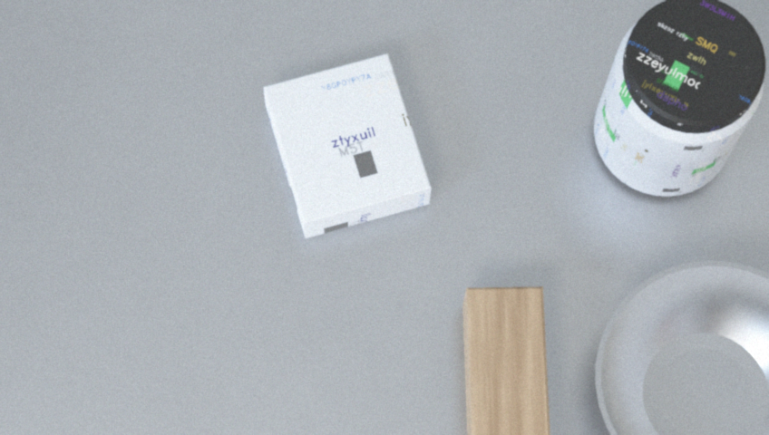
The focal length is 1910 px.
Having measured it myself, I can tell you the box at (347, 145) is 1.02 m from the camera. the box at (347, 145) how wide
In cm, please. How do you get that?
Depth ≈ 102.0 cm (your figure)
Edge pixels: (284, 163), (411, 126)
Size in pixels = √((411 − 284)² + (163 − 126)²) = 132 px
Physical size = depth × size in pixels ÷ focal length = 102.0 × 132 ÷ 1910 = 7.0 cm
